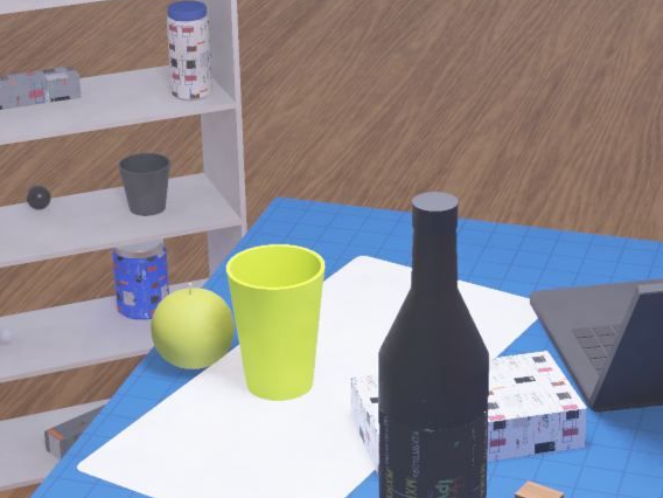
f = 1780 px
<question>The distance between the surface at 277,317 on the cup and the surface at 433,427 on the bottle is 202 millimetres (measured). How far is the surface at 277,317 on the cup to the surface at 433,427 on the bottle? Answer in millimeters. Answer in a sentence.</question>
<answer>The Euclidean distance from the surface at 277,317 on the cup to the surface at 433,427 on the bottle measures 202 millimetres.</answer>
